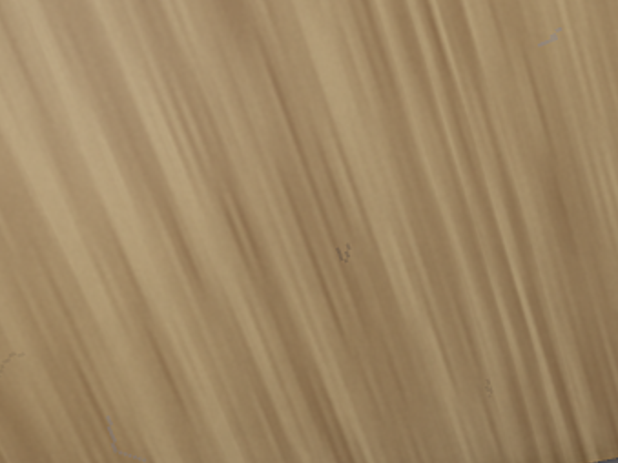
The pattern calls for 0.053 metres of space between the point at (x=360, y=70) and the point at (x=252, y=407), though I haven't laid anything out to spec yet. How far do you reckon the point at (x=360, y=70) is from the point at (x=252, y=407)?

0.058 metres.

